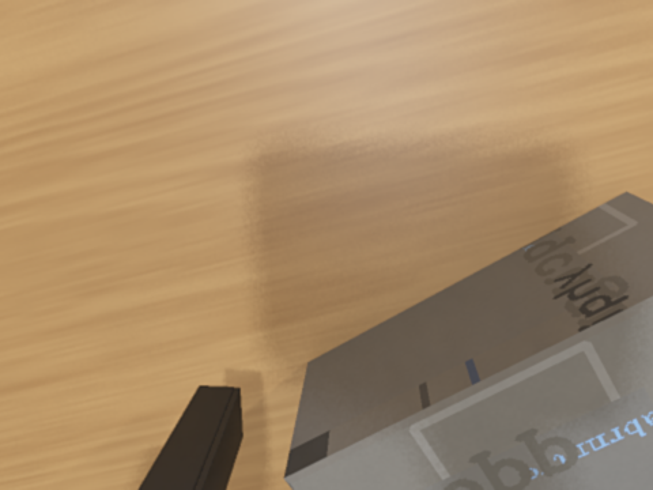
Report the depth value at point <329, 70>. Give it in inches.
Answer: About 3.6 inches.
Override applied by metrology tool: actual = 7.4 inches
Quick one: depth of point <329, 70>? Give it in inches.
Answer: 7.4 inches.
